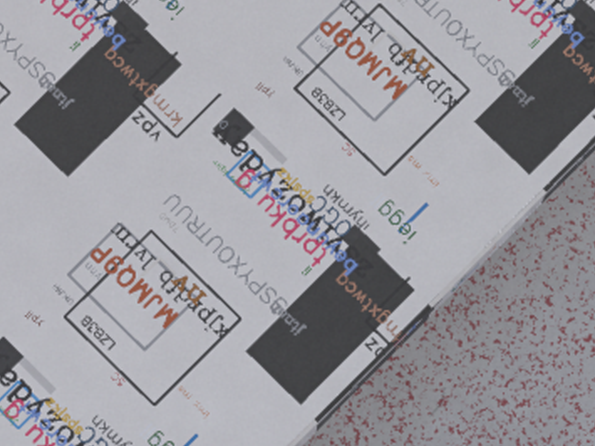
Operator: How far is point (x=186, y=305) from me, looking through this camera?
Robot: 0.828 m
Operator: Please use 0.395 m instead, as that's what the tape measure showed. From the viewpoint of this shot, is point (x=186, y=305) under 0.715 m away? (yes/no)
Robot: yes
